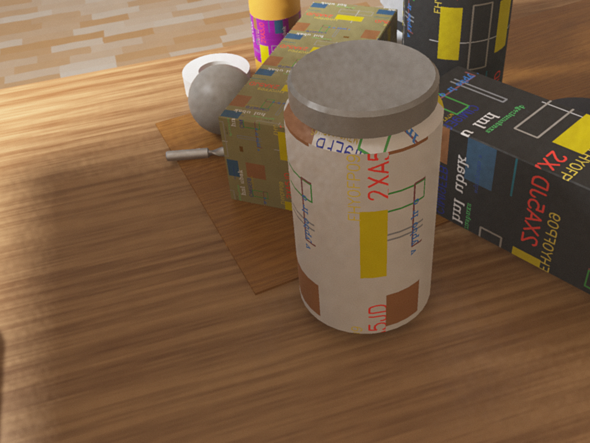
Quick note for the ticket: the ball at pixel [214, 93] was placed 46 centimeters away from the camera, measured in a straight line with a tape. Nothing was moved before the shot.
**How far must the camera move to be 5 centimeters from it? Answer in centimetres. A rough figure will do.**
41 centimeters.

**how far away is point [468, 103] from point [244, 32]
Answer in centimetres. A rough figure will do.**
Approx. 164 centimeters.

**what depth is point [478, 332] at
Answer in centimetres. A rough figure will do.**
Approx. 35 centimeters.

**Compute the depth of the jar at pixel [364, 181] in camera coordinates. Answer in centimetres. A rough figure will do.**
Approx. 28 centimeters.

